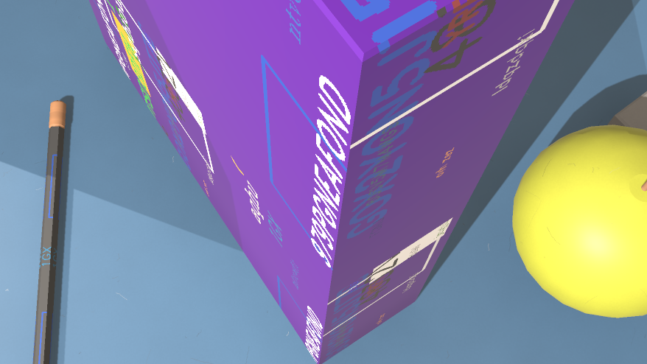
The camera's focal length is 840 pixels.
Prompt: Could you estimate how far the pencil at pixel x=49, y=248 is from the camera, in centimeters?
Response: 37.9 centimeters, roughly.

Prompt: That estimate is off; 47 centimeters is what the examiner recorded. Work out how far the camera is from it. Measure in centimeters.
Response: The depth is 47 centimeters.

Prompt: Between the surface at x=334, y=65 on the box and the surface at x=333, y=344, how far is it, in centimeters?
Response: 27.5 centimeters

